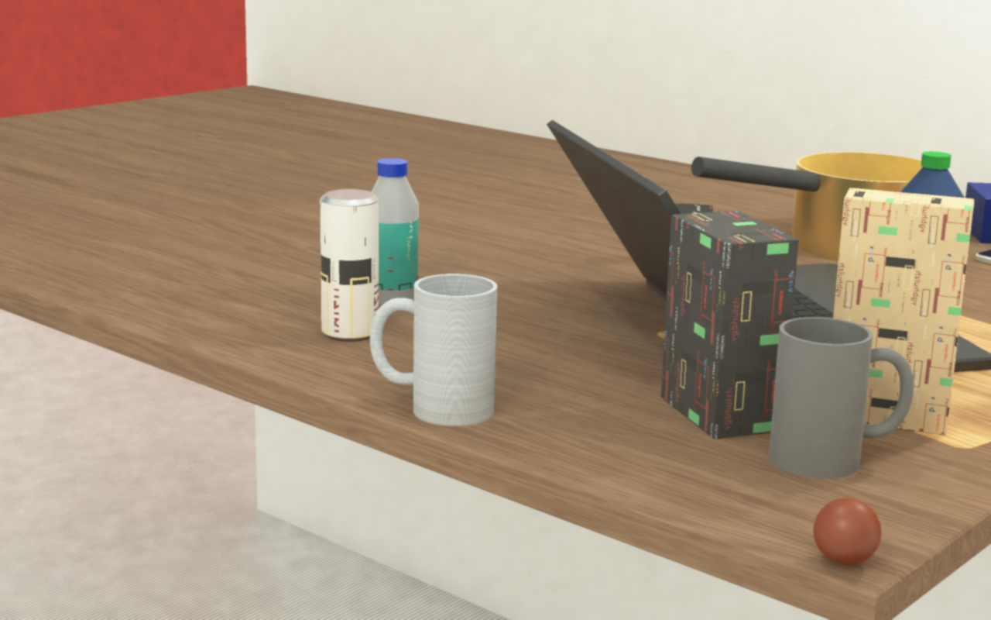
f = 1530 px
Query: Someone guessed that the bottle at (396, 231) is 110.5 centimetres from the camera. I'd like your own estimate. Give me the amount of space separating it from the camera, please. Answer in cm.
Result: 150.9 centimetres.
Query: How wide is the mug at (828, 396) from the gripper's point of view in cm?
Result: 10.6 centimetres.
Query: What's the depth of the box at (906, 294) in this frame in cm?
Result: 120.4 centimetres.
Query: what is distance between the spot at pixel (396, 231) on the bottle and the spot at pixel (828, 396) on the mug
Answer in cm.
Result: 53.7 centimetres.
